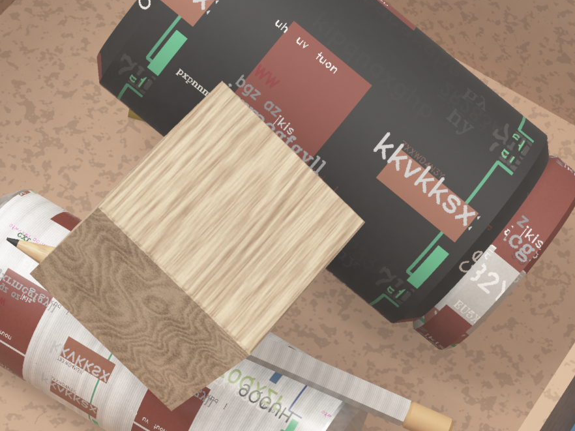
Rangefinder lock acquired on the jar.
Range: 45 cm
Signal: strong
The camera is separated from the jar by 45 cm.
